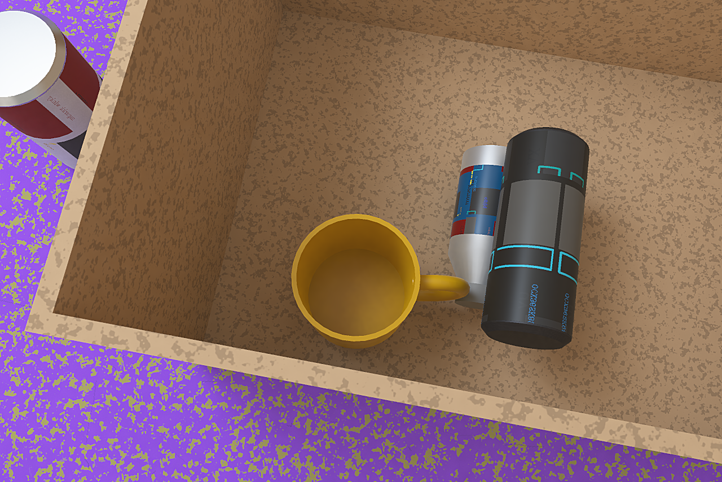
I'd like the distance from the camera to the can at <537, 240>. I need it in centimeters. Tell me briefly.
34.5 centimeters or so.
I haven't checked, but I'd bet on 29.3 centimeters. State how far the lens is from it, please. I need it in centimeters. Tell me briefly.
Roughly 34.5 centimeters.
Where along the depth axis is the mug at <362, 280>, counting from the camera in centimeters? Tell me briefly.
I'd say 43.9 centimeters.
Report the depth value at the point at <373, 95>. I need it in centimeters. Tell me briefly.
The point at <373, 95> sits about 47.8 centimeters away.
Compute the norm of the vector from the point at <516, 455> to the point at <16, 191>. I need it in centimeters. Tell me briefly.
Roughly 42.9 centimeters in a straight line.
